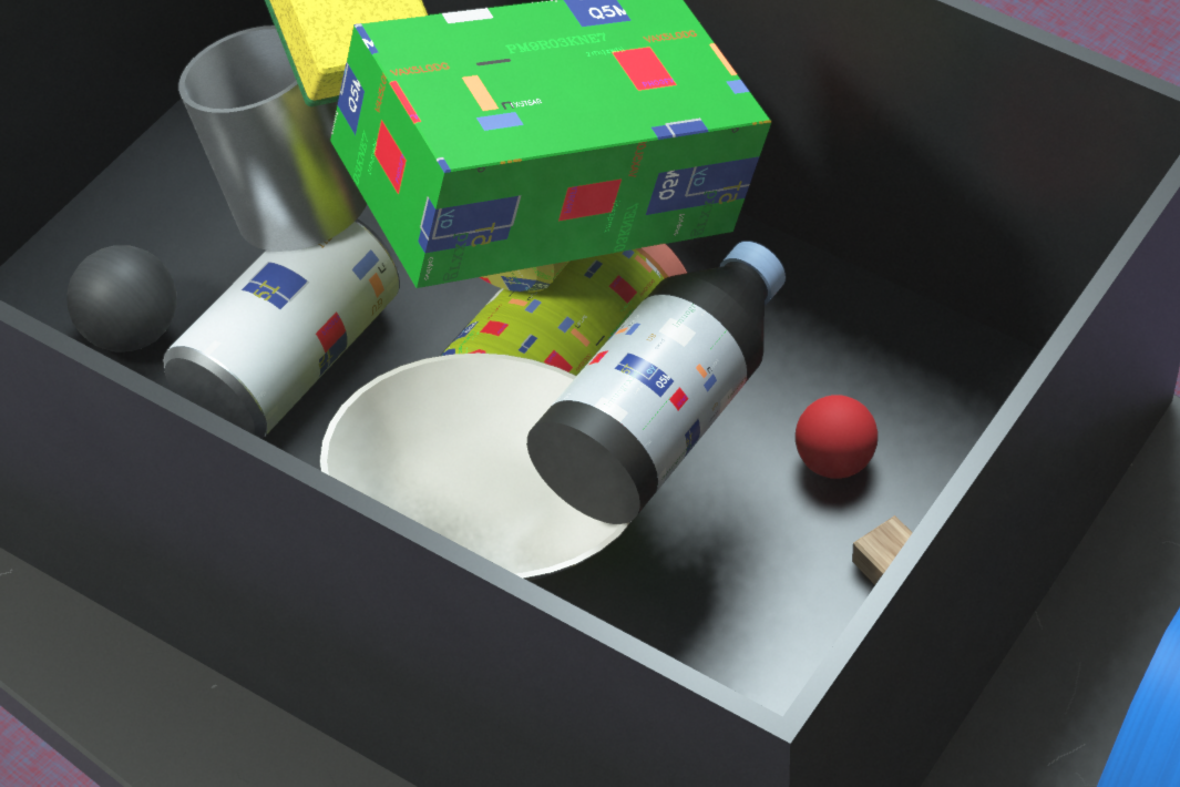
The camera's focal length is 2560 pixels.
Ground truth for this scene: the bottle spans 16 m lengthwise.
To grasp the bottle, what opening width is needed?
6.1 centimeters

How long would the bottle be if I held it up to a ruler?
It looks closer to 16 centimeters, so I'd double-check that 16 m.

